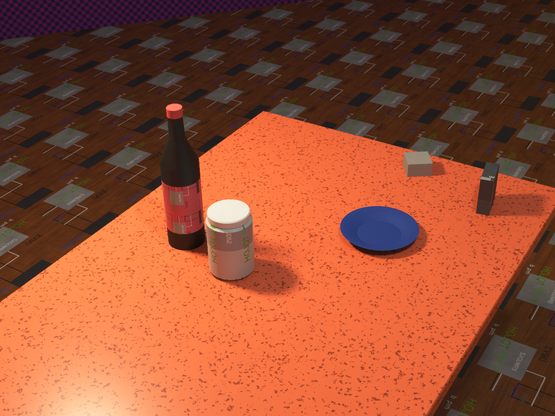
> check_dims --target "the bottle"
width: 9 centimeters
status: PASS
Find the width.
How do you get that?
Real size ≈ 9.0 cm, as given
No estimate is needed, so the answer is 9.0 cm.
